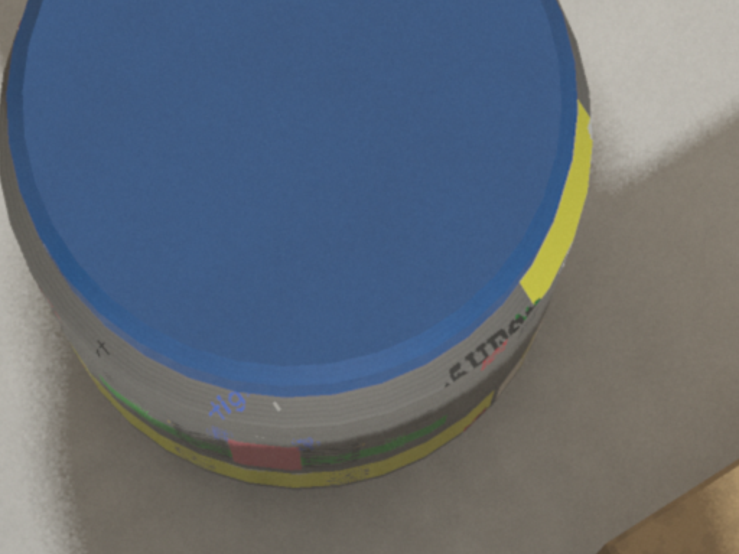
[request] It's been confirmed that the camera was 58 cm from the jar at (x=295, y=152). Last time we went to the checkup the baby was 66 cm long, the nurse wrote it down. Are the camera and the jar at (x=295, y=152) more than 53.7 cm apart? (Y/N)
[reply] Y
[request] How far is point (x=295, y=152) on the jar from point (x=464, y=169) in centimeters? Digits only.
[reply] 2.7
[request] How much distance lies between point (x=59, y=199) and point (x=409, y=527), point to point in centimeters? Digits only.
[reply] 15.8
